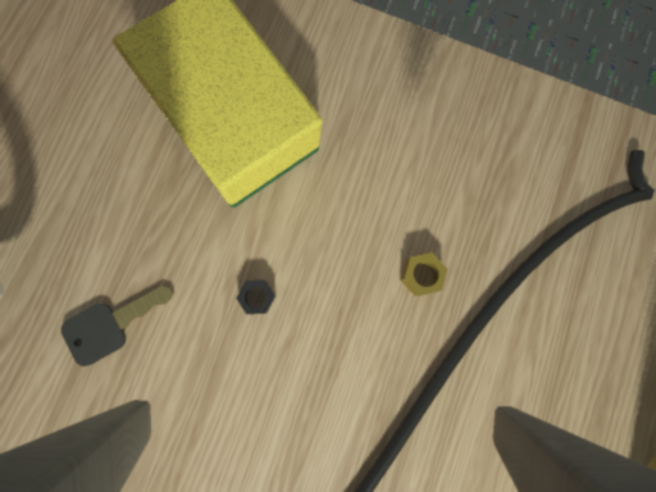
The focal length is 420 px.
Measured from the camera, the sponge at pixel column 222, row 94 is 18.7 centimeters away.
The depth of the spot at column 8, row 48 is 22.1 centimeters.
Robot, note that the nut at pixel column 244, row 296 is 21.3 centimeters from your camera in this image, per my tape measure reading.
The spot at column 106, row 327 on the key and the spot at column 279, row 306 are 8.6 centimeters apart.
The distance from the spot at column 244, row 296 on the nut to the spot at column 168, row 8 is 14.3 centimeters.
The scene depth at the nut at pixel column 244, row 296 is 21.3 centimeters.
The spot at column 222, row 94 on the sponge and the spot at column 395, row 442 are 18.7 centimeters apart.
